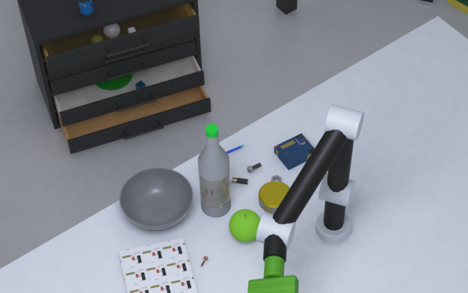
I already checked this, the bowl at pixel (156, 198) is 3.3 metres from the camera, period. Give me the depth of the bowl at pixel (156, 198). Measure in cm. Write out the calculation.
Depth = 330.0 cm (from the question)
No estimate is needed, so the answer is 330.0 cm.
